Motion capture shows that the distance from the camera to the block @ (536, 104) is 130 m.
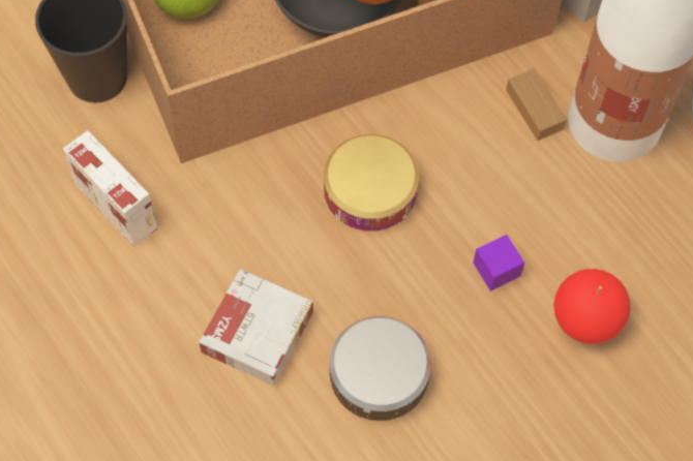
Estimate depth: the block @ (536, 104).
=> Roughly 130.4 centimetres. The 130 m figure must have the wrong number or unit.
